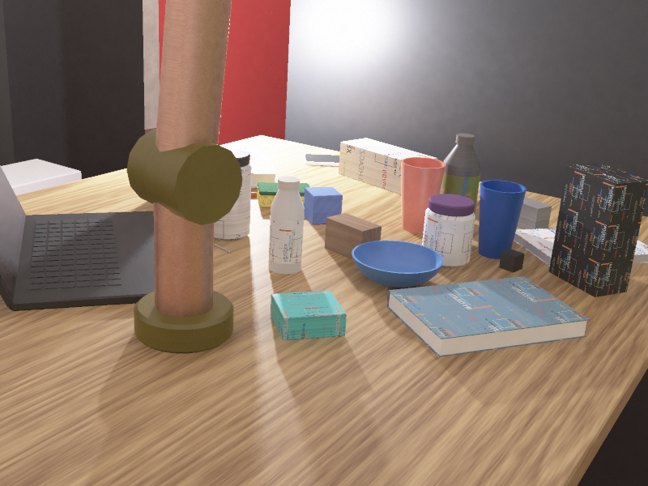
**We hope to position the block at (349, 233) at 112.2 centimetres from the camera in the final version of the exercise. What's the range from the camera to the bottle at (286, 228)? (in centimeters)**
~110 centimetres

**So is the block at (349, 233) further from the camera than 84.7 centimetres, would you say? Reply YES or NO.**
YES

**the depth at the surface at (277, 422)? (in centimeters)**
~77.3 centimetres

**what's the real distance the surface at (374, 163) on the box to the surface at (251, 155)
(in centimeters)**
~25.6 centimetres

